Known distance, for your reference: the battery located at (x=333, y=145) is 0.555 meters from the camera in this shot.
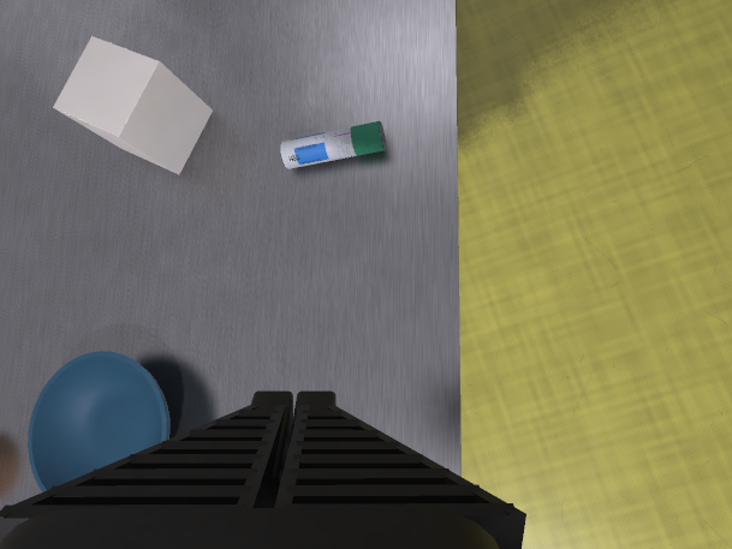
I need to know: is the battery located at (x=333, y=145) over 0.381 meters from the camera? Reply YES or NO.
YES.
